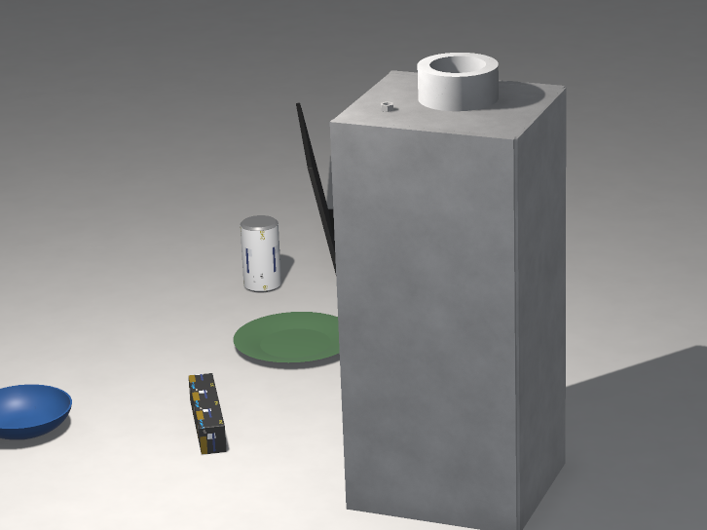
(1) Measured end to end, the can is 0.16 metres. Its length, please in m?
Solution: No need to estimate: it's 0.16 metres.
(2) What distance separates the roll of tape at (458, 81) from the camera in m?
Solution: 3.57 metres from the camera.
